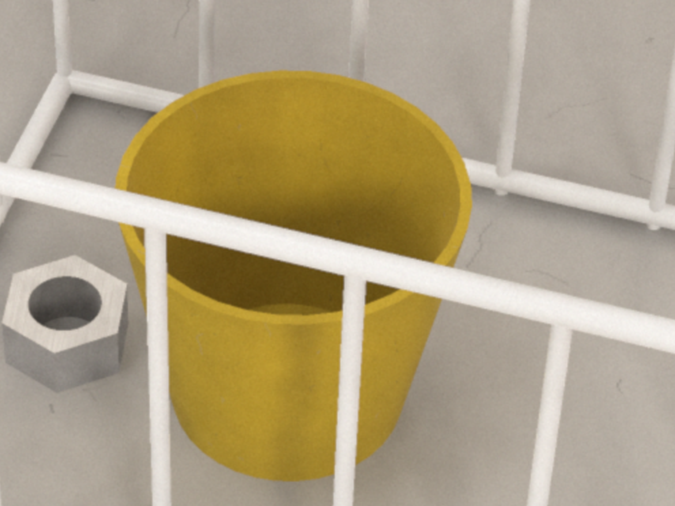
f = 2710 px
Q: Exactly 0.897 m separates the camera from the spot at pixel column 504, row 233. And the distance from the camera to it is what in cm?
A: 89.7 cm
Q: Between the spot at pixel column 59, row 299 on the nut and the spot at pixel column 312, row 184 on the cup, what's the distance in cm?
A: about 9.1 cm
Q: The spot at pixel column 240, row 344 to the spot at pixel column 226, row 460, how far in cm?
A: about 7.2 cm
